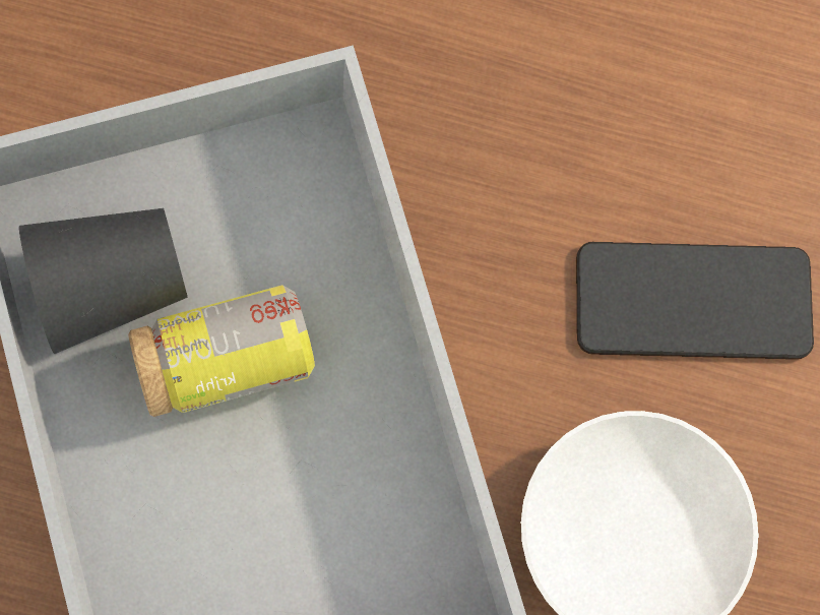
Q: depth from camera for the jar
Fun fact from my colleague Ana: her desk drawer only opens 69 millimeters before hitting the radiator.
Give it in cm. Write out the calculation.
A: Real size ~ 6.0 cm
Edge pixels: (209, 305), (234, 397)
Apparent size = sqrt((234 - 209)**2 + (397 - 305)**2) = 95 px
Focal length ~ 1920 px
Distance from the camera = focal length * real size / apparent size = 1920 * 6.0 / 95 = 121.3 cm
